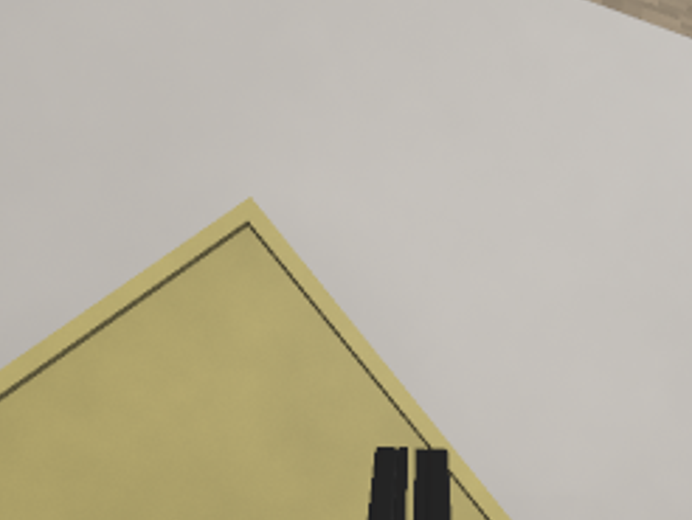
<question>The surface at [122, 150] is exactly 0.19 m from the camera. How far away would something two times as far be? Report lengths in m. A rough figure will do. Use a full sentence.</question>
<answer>That would be 0.38 m.</answer>
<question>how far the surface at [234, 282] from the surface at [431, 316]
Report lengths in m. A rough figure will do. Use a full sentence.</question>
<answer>The direct distance between the surface at [234, 282] and the surface at [431, 316] works out to 0.06 m.</answer>
